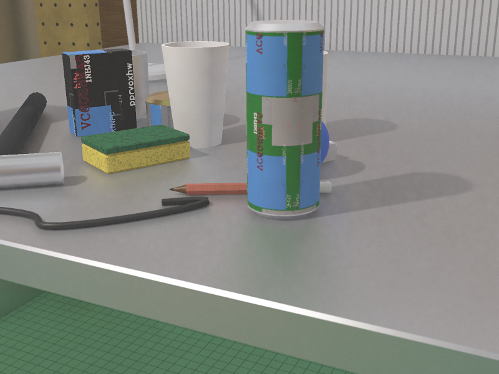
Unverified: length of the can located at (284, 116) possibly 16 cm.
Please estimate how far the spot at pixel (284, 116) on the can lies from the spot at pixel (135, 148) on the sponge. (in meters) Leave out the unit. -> 0.19
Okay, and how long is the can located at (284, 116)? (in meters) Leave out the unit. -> 0.134
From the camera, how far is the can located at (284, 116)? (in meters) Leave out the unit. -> 0.414
